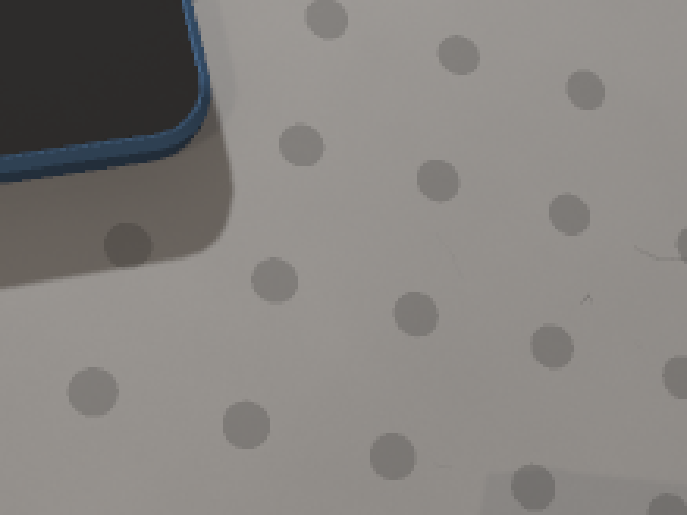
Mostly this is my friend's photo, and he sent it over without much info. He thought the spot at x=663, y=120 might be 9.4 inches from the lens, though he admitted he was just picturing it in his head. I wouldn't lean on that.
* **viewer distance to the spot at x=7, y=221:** 10.1 inches
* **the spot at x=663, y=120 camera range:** 11.3 inches
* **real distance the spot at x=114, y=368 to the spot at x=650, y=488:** 3.2 inches
